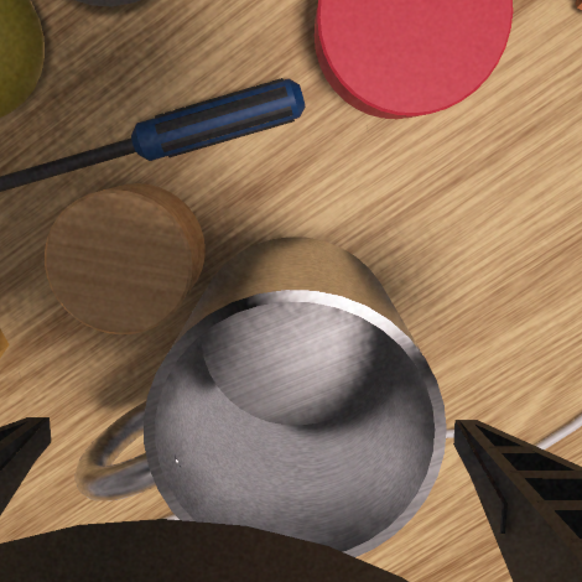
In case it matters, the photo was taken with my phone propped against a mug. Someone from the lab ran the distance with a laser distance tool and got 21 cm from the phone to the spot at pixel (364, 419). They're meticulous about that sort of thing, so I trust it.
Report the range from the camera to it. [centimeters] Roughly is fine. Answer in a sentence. Seen from the camera, the spot at pixel (364, 419) lies at a depth of 21 cm.
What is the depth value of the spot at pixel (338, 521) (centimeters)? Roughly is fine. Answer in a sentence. Relative to the camera, the spot at pixel (338, 521) sits at a depth of 17 cm.
